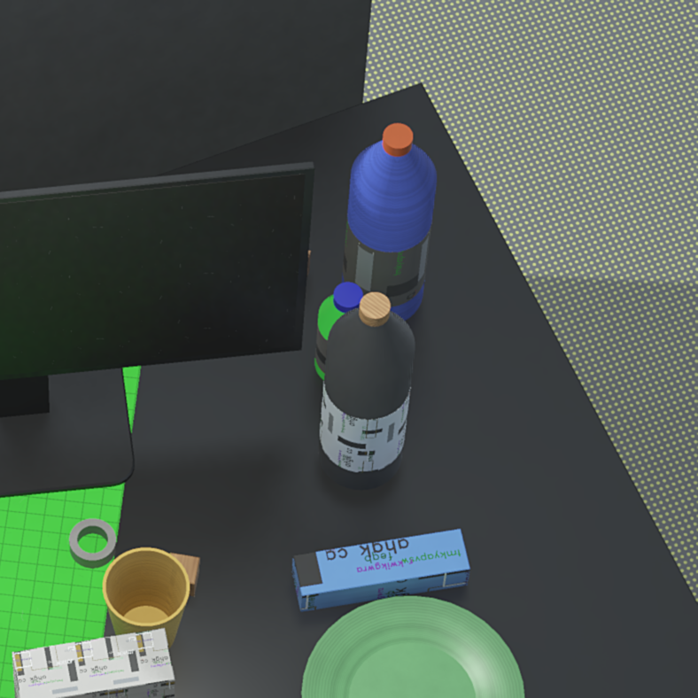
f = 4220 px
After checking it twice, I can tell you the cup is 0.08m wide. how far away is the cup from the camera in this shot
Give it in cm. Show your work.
True span ≈ 8.0 cm (your figure)
Edges: (103, 583), (185, 604)
Apparent span = sqrt((185 - 103)^2 + (604 - 583)^2) = 85 px
Distance from the camera = focal length * true span / apparent span = 4220 * 8.0 / 85 = 397.2 cm
